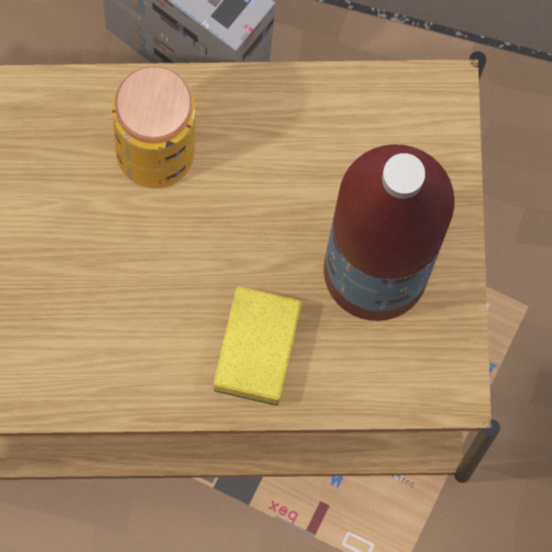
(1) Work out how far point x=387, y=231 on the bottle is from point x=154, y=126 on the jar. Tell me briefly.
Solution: Straight-line distance, point x=387, y=231 on the bottle to point x=154, y=126 on the jar: 0.23 metres.
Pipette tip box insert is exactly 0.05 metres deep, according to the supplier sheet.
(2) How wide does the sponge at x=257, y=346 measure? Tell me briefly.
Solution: In reality, the sponge at x=257, y=346 is 0.06 metres wide.
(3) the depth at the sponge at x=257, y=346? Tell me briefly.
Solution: Measured from the camera, the sponge at x=257, y=346 is 2.32 metres away.
